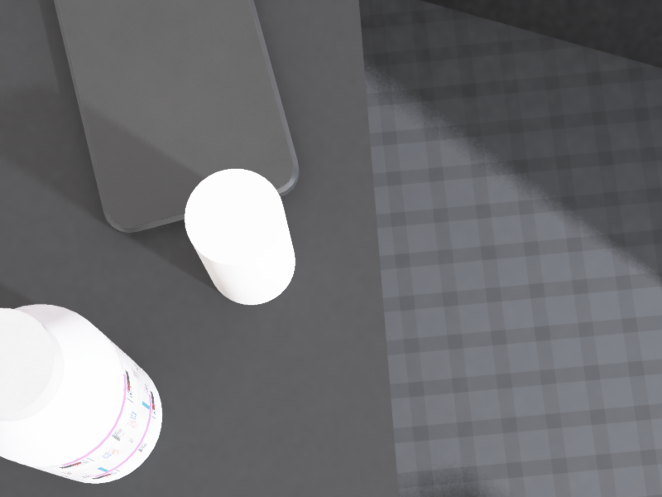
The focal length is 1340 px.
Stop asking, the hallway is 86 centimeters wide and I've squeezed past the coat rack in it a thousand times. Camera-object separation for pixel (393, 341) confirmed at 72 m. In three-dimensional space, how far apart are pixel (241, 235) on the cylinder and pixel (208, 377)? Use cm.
about 8 centimeters
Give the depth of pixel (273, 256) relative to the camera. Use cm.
about 45 centimeters
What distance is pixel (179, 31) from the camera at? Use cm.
about 53 centimeters
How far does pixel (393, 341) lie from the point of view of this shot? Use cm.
About 72 centimeters, going by the photo. Is 72 m a typo?
